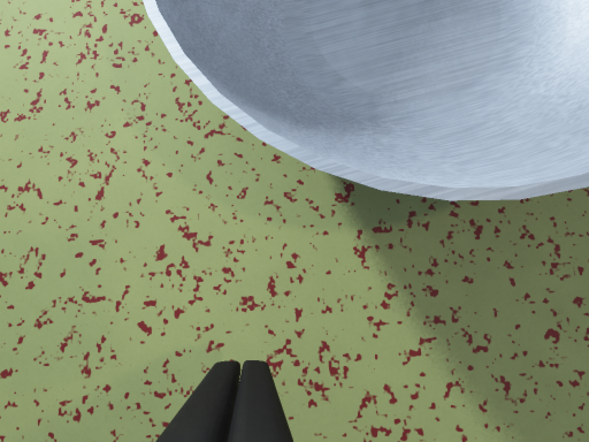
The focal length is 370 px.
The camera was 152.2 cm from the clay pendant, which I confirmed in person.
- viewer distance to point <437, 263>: 12.5 cm
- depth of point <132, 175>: 13.5 cm
